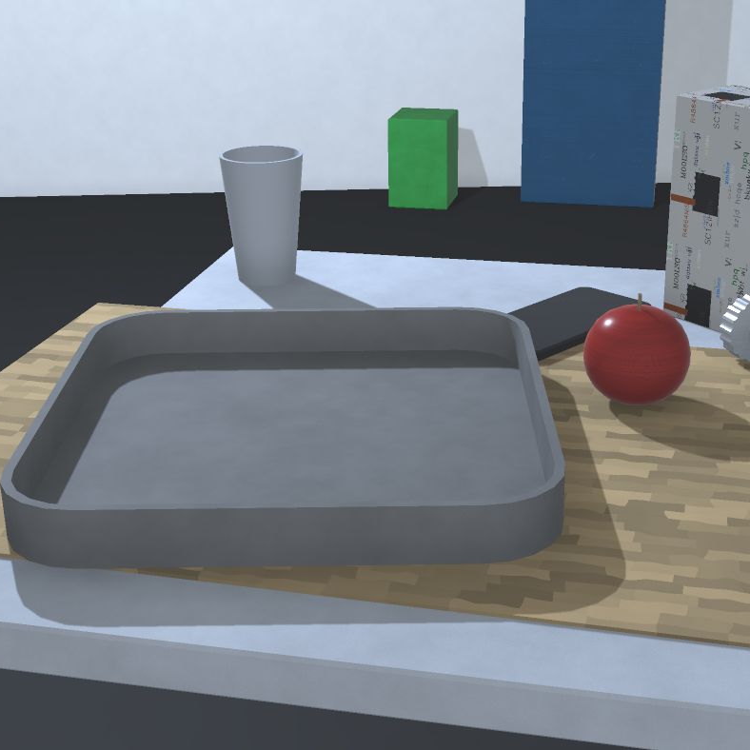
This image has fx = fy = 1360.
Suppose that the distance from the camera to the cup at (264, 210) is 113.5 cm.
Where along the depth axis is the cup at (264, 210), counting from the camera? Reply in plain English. Using the given value, 113.5 cm.
